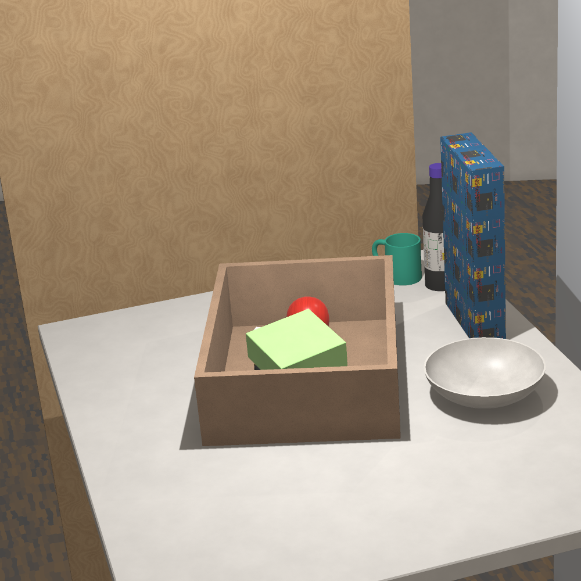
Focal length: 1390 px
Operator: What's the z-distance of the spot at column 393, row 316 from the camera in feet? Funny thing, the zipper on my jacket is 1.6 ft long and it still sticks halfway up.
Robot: 7.2 ft
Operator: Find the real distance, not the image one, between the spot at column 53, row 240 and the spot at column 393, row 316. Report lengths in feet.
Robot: 2.6 ft
